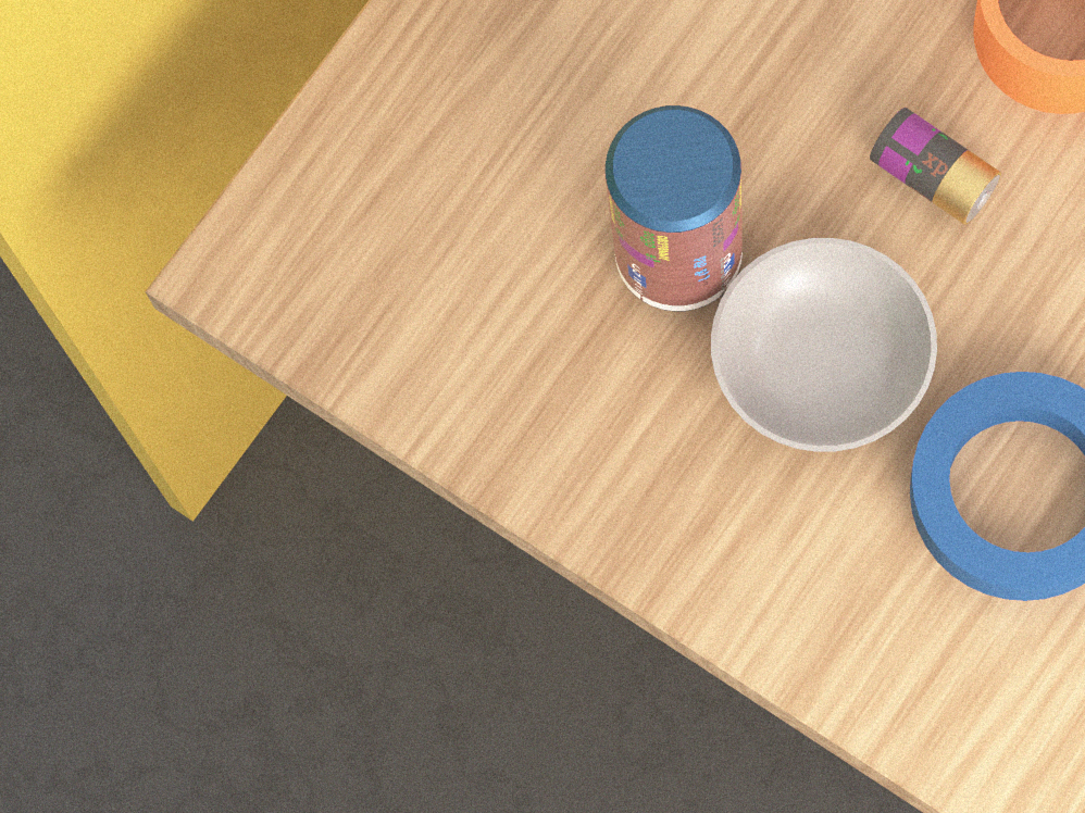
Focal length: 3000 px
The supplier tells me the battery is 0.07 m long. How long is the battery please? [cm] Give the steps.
Actual span ≈ 7.0 cm (given)
So the length is 7.0 cm.
